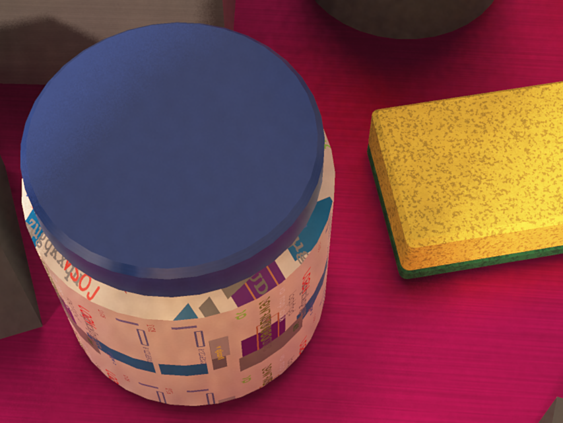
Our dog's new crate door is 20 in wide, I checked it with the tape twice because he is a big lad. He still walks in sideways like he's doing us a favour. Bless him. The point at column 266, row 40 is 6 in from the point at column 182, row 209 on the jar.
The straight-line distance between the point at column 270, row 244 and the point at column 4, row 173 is 5 in.
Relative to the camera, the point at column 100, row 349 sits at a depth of 11 in.
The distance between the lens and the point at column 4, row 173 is 14 in.
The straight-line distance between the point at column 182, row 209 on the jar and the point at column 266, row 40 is 6 in.
